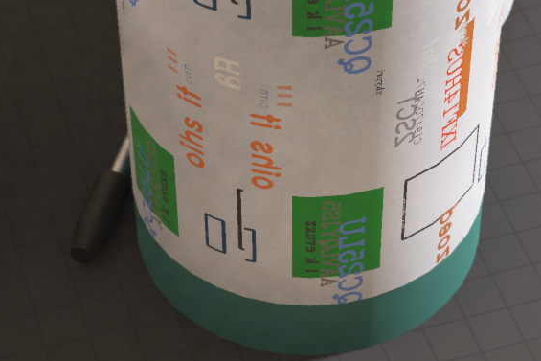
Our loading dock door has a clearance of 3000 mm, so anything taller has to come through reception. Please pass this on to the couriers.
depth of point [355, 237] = 349 mm
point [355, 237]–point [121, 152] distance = 72 mm
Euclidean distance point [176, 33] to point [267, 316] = 67 mm
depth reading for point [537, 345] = 374 mm
